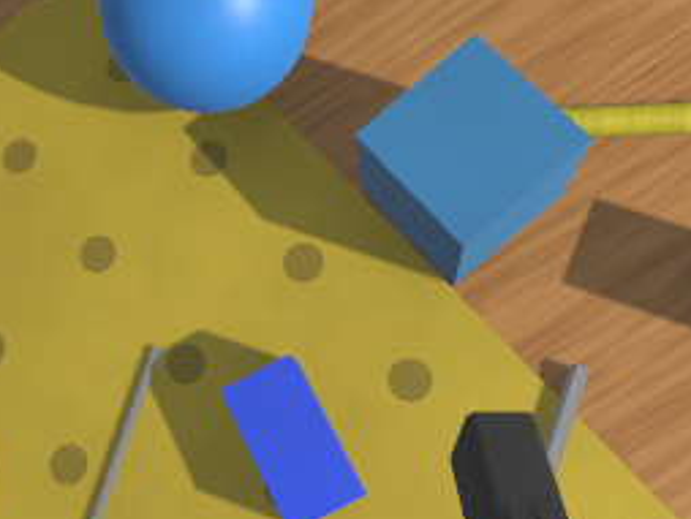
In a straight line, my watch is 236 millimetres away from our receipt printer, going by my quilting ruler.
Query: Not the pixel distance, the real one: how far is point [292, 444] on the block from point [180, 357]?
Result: 54 millimetres.
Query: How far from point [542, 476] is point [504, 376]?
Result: 142 millimetres.
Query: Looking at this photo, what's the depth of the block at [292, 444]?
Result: 218 millimetres.
